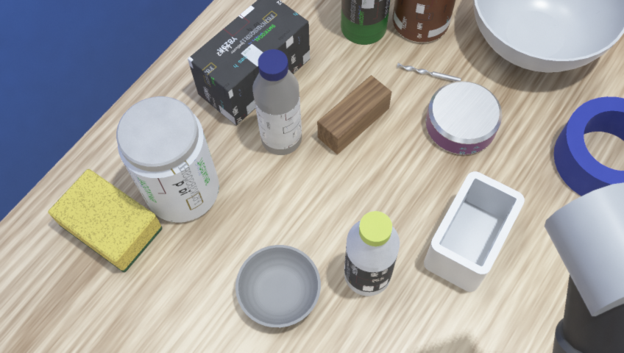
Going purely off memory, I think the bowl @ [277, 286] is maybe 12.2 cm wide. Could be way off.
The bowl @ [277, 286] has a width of 8.9 cm.
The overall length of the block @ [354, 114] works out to 9.8 cm.
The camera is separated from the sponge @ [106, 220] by 75.2 cm.
